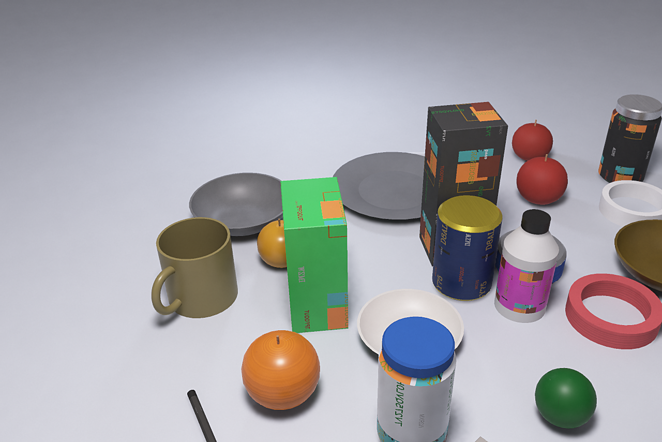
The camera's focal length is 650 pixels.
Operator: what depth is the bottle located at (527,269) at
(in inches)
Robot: about 28.1 inches
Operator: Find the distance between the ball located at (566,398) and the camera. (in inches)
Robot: about 23.8 inches
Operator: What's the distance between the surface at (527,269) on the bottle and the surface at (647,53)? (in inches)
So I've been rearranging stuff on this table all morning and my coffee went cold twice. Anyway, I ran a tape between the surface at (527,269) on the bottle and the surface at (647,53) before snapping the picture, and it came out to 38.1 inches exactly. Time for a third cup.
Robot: 38.1 inches
